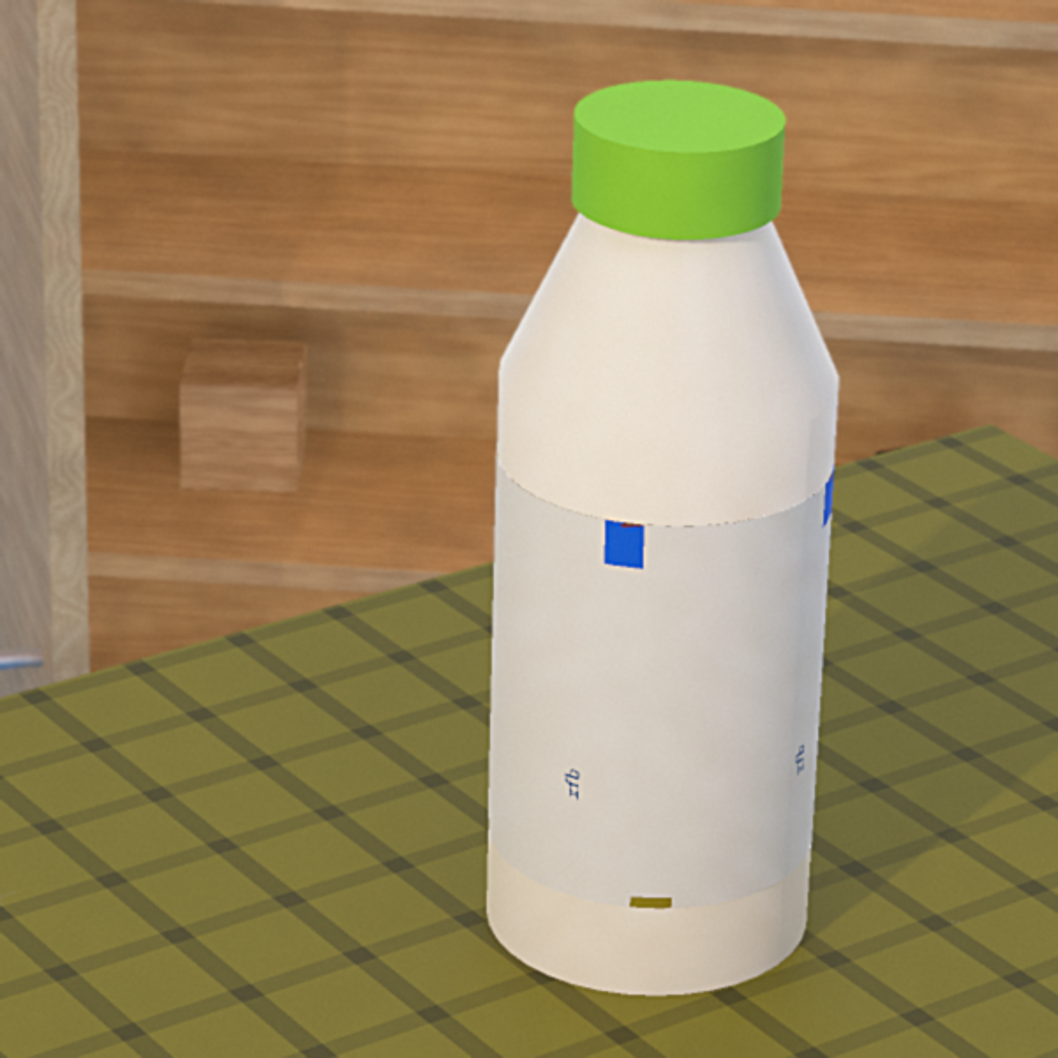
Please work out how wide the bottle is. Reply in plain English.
Approximately 4.8 cm.
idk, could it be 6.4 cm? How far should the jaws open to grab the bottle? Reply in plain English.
That'd be about 4.8 cm.
